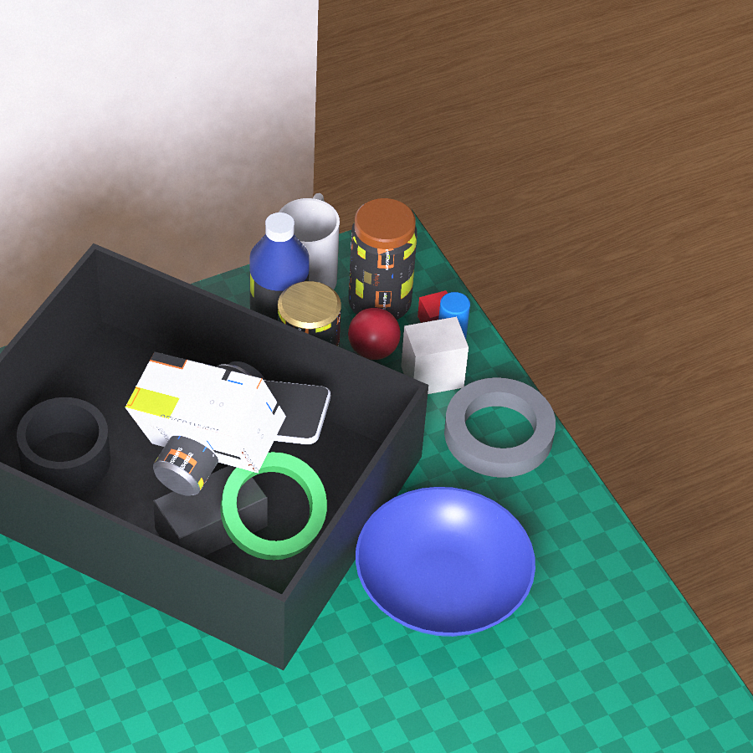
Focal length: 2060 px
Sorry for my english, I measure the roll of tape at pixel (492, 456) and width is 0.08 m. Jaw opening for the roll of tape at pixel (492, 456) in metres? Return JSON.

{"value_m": 0.08}

